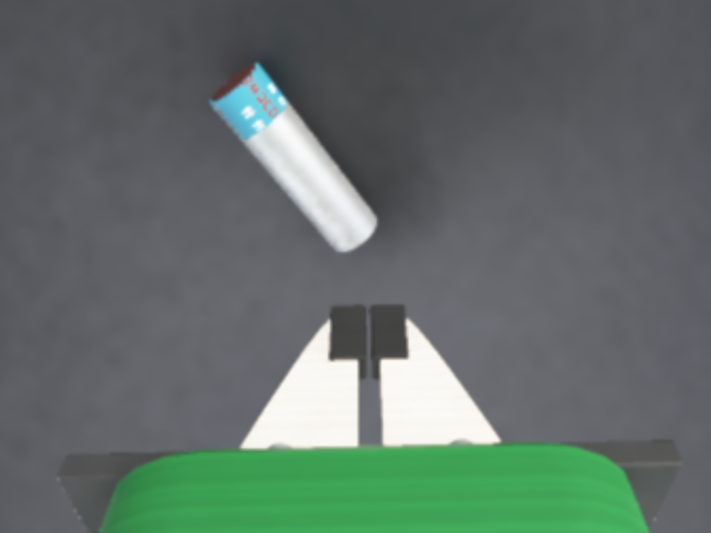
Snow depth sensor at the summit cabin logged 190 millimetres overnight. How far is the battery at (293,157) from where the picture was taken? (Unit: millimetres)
The camera is 147 millimetres from the battery at (293,157).
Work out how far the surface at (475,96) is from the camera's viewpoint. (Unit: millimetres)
The camera is 151 millimetres from the surface at (475,96).
